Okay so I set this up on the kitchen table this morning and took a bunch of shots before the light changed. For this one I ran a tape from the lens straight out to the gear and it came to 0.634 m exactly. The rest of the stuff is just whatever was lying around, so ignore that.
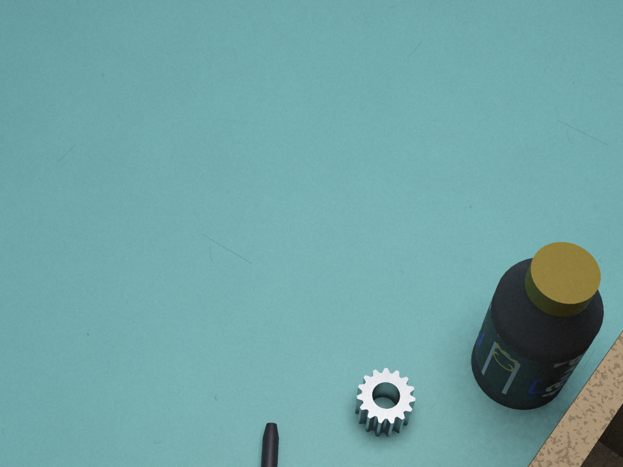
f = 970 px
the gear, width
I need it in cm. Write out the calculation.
Distance ~ 63.4 cm (from the question)
Edges: (356, 395), (412, 410)
Apparent size = sqrt((412 - 356)**2 + (410 - 395)**2) = 58 px
Physical size = distance * apparent size / focal length = 63.4 * 58 / 970 = 3.8 cm
